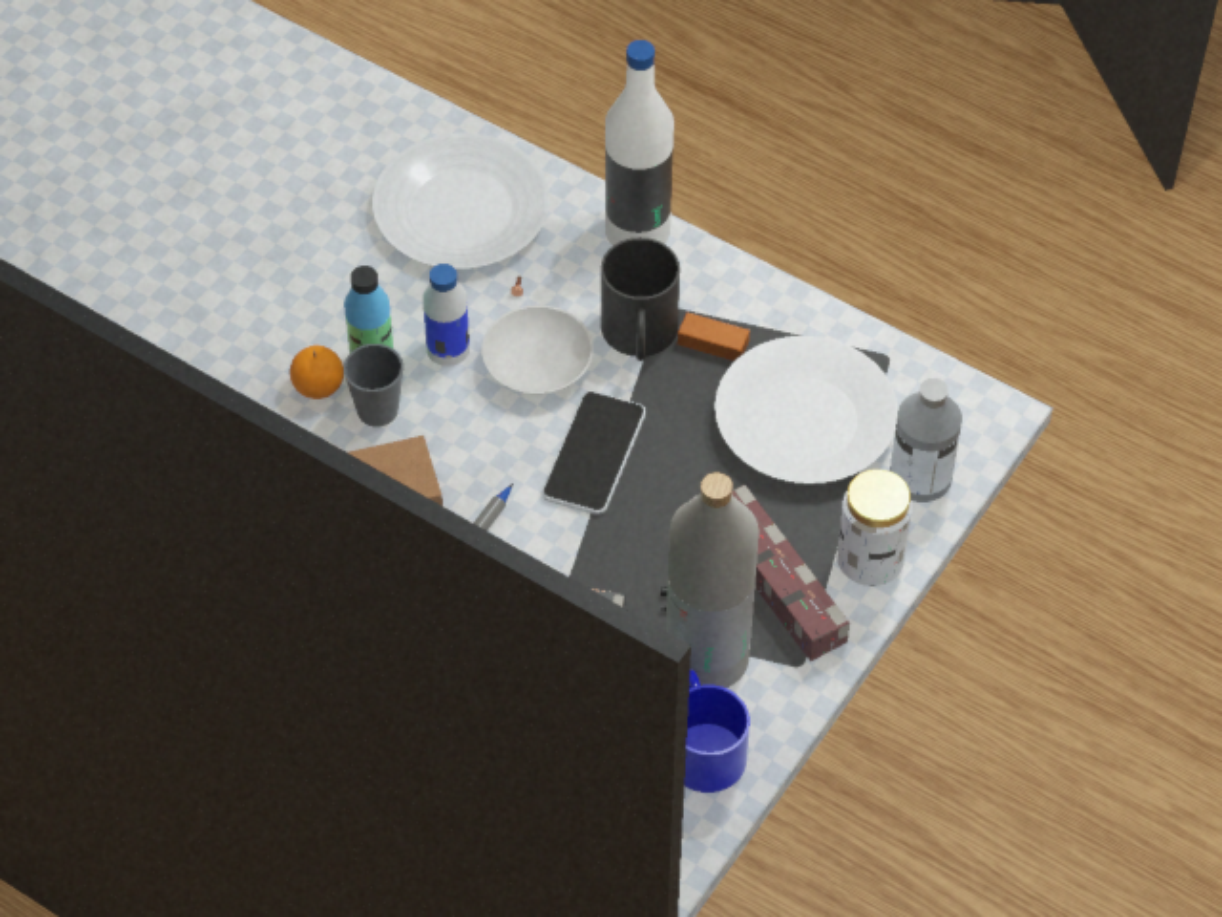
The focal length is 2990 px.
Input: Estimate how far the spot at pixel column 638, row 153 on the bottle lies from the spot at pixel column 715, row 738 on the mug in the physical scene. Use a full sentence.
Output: Taking depth into account, the spot at pixel column 715, row 738 on the mug and the spot at pixel column 638, row 153 on the bottle are 0.67 m apart.
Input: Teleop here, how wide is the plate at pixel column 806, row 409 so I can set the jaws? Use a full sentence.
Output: The physical width of the plate at pixel column 806, row 409 comes out to 0.2 m.
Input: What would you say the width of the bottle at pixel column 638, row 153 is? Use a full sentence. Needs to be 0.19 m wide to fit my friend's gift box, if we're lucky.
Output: The width across the bottle at pixel column 638, row 153 works out to 0.07 m.
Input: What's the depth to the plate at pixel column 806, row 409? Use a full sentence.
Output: The camera sees the plate at pixel column 806, row 409 at a depth of 3.31 m.
